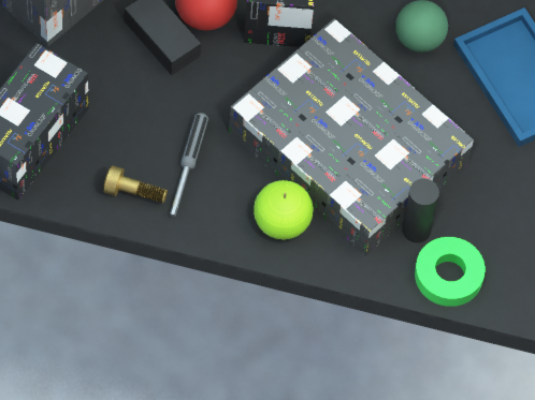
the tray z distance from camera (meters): 3.19
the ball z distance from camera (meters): 3.17
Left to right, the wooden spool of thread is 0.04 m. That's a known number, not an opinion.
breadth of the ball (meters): 0.06
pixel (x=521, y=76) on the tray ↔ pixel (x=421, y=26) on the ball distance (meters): 0.13
